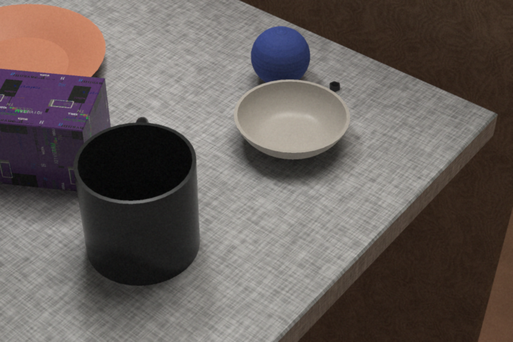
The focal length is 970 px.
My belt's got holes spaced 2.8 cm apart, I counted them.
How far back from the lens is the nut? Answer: roughly 93.9 cm
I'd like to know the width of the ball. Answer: roughly 5.5 cm
